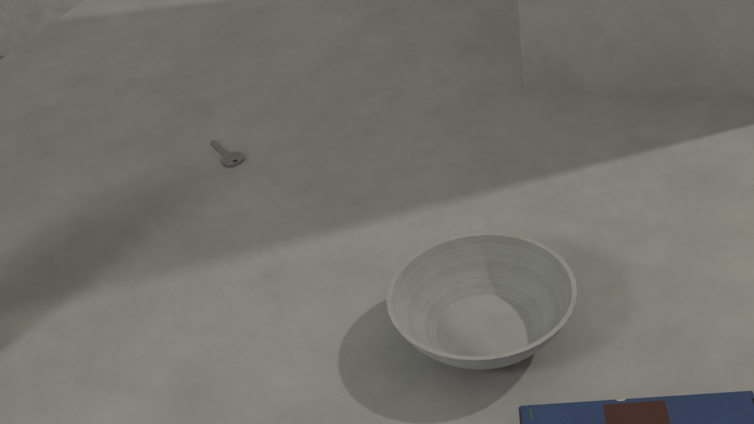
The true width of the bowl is 0.12 metres.
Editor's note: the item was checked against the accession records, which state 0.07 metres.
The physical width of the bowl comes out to 0.07 metres.
